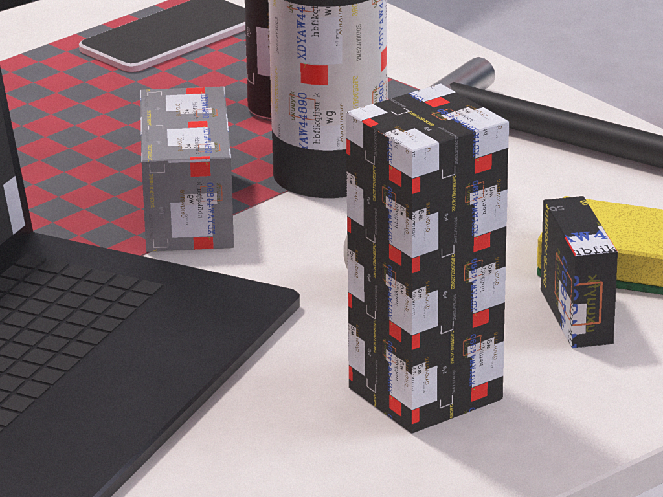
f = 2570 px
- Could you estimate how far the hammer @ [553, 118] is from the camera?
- 2m
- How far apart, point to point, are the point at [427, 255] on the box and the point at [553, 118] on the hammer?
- 0.45m
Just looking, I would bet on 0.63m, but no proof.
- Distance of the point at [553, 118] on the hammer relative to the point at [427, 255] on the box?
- 0.45m
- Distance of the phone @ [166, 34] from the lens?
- 2.2m
